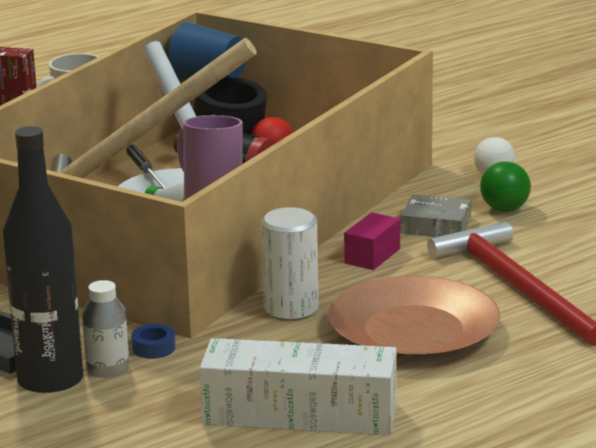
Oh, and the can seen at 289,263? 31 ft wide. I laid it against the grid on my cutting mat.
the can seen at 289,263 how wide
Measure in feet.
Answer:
About 0.2 ft, going by the photo. Is 31 ft a typo?
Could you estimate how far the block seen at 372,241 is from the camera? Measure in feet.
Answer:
Roughly 7.7 ft.
